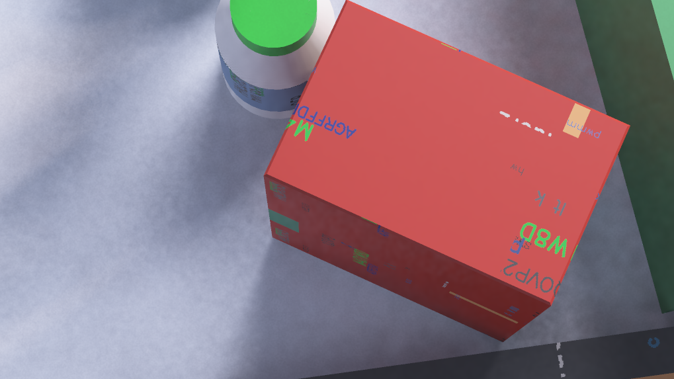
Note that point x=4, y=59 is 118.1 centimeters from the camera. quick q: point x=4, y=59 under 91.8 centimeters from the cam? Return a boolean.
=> false
